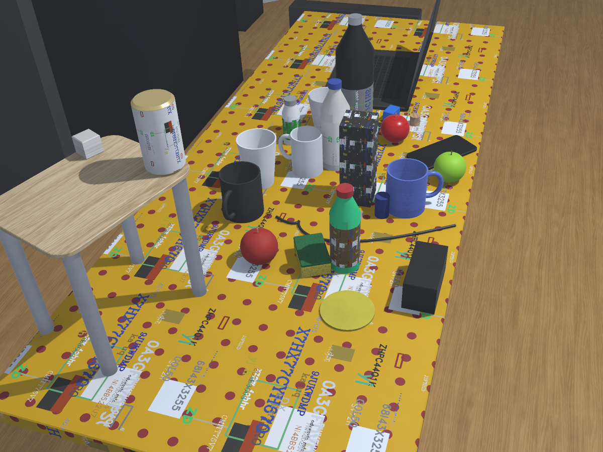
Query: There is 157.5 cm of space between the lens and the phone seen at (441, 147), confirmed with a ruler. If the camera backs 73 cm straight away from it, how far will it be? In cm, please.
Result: 230.5 cm
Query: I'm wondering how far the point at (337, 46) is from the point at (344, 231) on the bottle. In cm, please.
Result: 50.7 cm
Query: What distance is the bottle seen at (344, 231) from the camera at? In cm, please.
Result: 119.1 cm
